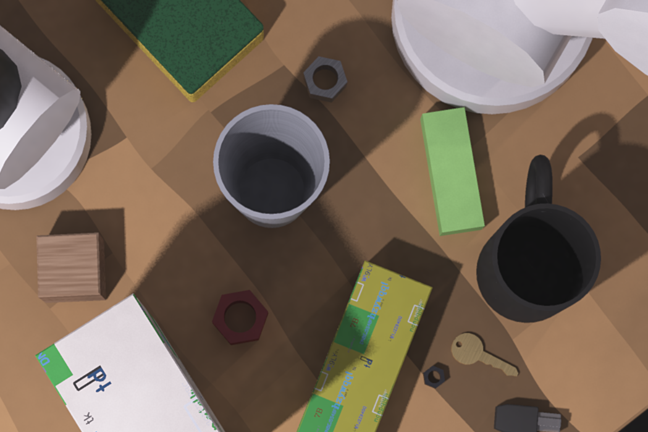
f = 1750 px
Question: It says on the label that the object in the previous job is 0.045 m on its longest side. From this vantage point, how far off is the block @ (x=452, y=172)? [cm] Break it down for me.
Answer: True size: about 8.1 cm
Endpoints: (441, 111), (462, 232)
Apparent size = sqrt((462 - 441)^2 + (232 - 111)^2) = 123 px
Depth = focal length * true size / apparent size = 1750 * 8.1 / 123 = 115.2 cm
